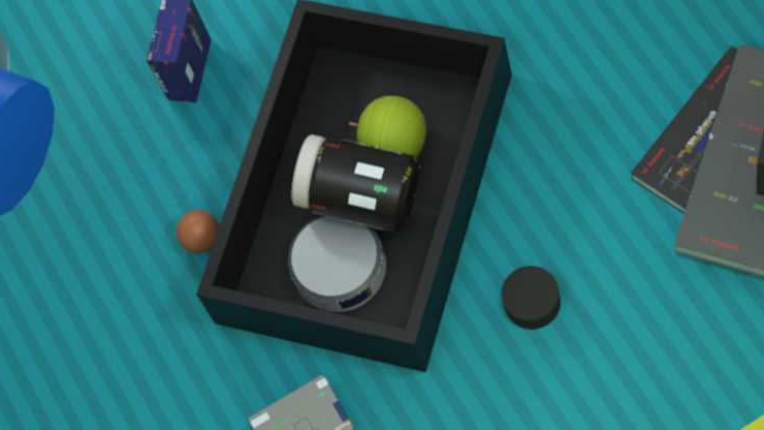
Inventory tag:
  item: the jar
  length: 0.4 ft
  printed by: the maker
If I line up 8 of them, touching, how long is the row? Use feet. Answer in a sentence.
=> It works out to 3.2 ft.
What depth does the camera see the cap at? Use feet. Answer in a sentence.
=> Relative to the camera, the cap sits at a depth of 6.9 ft.
